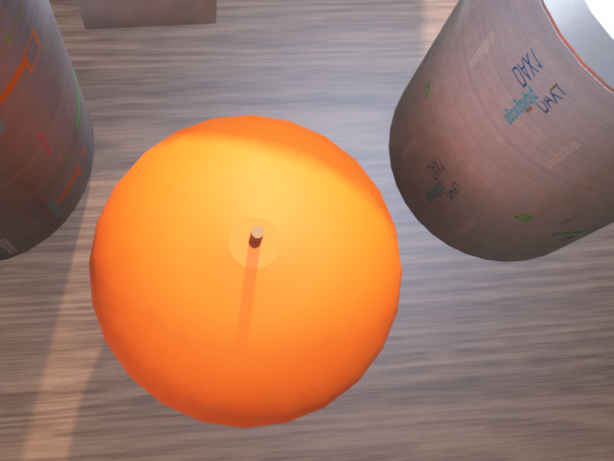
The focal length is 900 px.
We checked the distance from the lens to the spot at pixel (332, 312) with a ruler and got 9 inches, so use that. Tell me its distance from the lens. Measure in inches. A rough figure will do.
The stated value is 9 inches.
